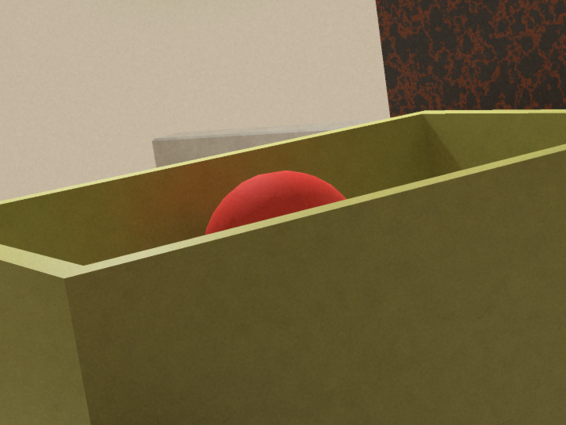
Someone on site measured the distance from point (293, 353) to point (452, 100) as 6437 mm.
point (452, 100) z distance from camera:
6785 mm
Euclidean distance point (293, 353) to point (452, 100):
6437 mm
